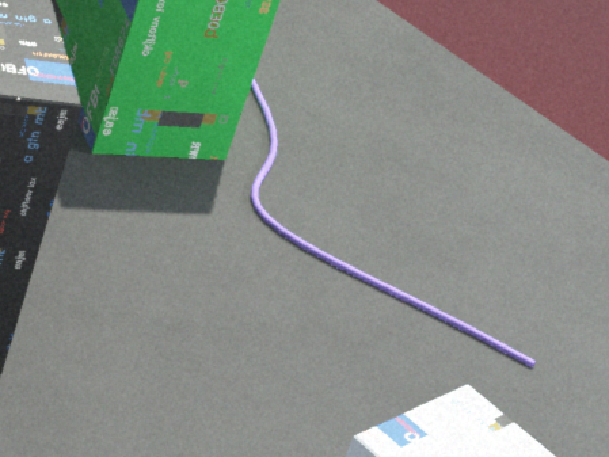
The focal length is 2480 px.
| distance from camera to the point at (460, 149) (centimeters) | 121.5 |
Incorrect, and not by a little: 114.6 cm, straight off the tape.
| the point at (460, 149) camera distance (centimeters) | 114.6 |
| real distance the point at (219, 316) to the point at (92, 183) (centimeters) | 9.1 |
